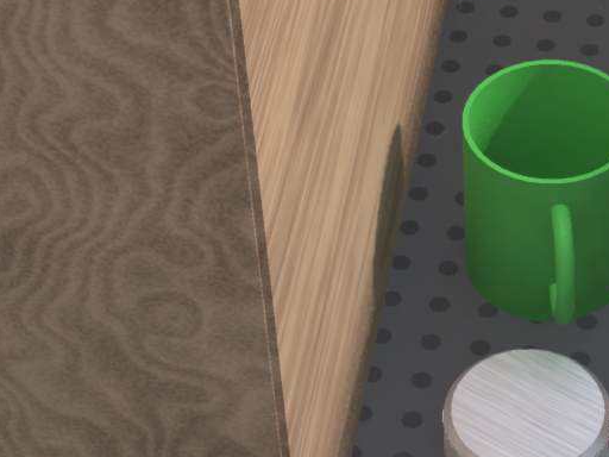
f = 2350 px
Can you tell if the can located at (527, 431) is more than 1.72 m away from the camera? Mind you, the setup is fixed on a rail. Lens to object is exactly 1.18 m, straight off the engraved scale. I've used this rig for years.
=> No.
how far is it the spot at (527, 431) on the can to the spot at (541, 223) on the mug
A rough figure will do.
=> I get 0.11 m.
